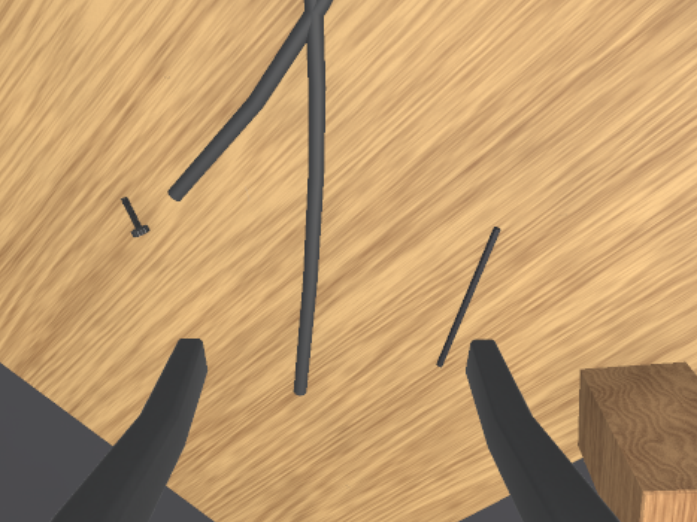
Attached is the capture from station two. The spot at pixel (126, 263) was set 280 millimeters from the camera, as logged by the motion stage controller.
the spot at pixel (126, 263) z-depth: 280 millimeters
